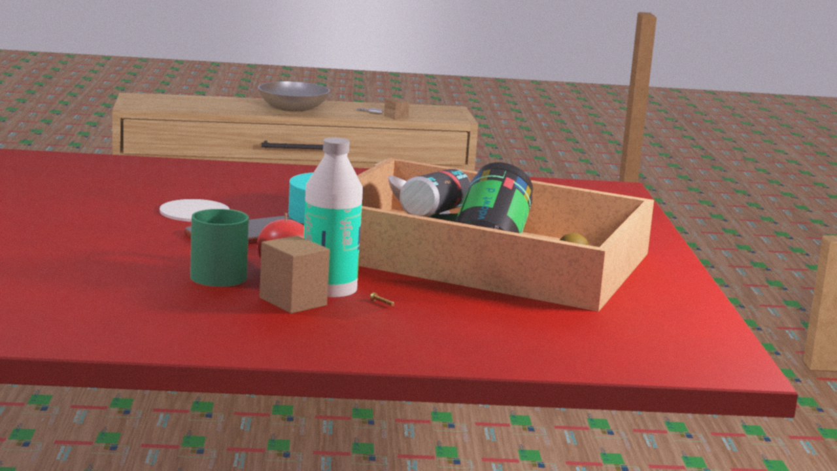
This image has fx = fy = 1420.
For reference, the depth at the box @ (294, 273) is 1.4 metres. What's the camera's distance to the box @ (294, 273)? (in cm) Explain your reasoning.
Distance ~ 140.0 cm (your figure)
No estimate is needed, so the answer is 140.0 cm.
